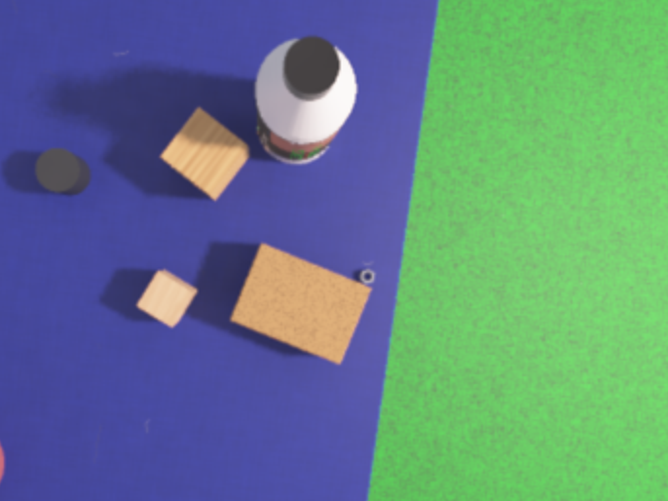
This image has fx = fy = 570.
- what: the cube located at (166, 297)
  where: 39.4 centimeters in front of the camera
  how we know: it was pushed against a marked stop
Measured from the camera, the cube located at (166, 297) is 39.4 centimeters away.
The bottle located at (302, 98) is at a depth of 30.9 centimeters.
